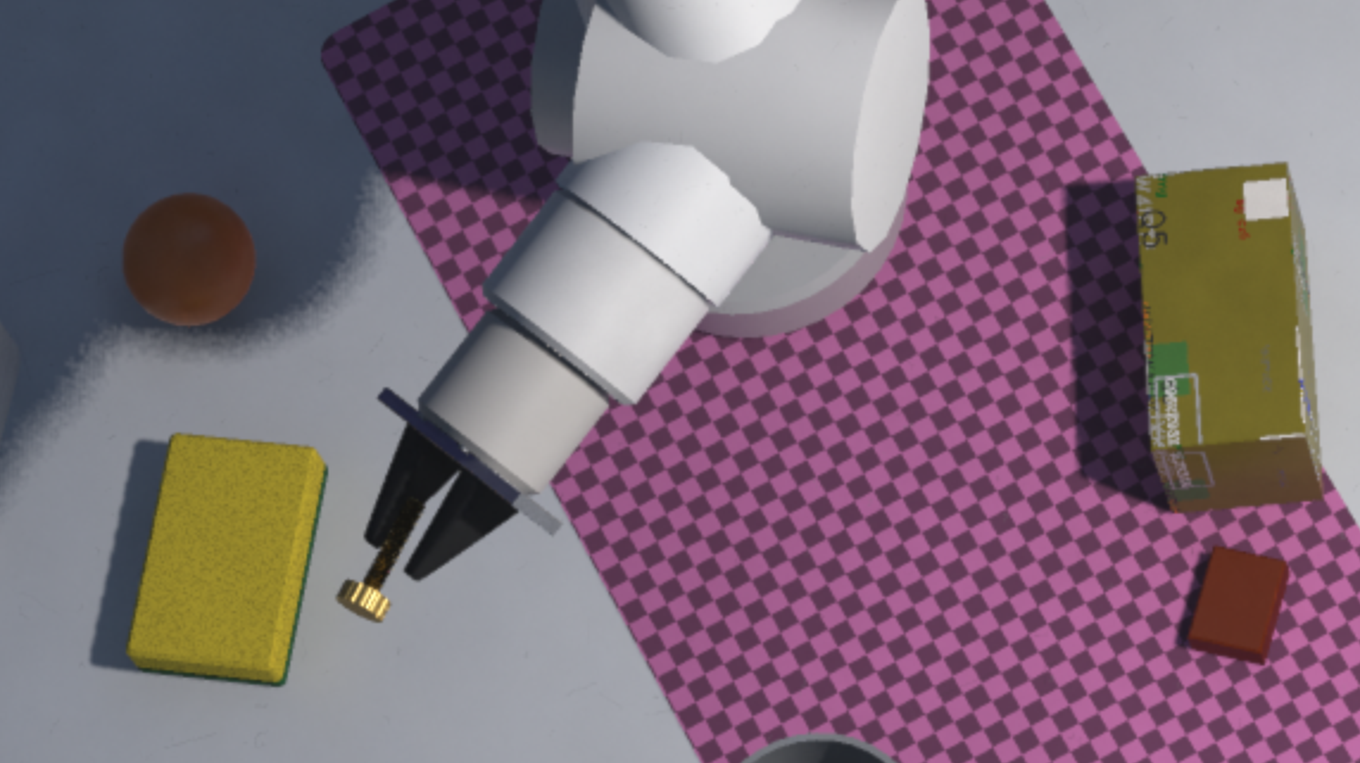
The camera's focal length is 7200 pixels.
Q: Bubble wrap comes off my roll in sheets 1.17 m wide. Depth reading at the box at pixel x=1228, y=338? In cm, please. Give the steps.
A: Physical size ~ 14.0 cm
Edges: (1216, 168), (1239, 508)
Apparent size = sqrt((1239 - 1216)**2 + (508 - 168)**2) = 341 px
Depth = focal length * physical size / apparent size = 7200 * 14.0 / 341 = 295.6 cm
